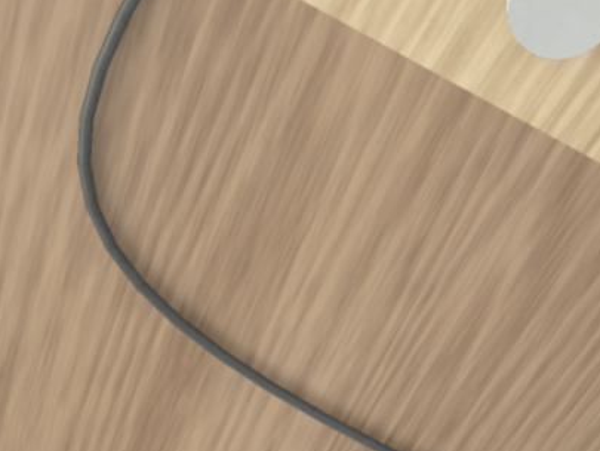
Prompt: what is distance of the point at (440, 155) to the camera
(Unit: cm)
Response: 19.9 cm

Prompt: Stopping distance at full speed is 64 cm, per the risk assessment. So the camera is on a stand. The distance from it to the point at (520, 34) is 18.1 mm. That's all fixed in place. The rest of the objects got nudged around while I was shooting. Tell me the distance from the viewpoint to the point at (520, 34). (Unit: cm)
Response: 18.1 mm can't be right. It looks like about 18.1 cm.

